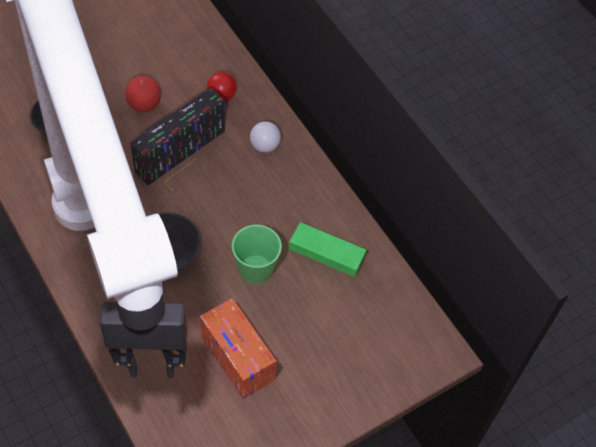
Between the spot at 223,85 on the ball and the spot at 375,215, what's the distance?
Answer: My estimate is 43 cm.
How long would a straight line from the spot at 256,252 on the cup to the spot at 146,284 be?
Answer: Roughly 63.9 cm in a straight line.
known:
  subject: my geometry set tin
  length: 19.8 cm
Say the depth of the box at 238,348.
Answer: Depth: 163.5 cm.
